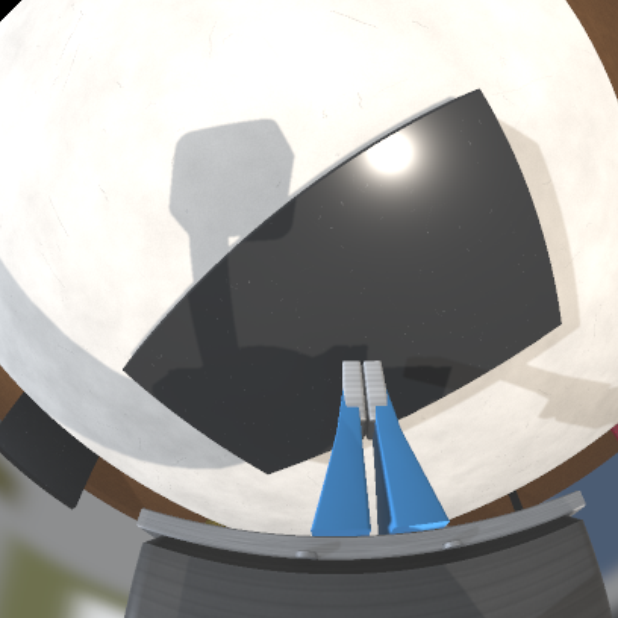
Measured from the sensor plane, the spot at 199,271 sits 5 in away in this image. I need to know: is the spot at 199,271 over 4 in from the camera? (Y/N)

Y

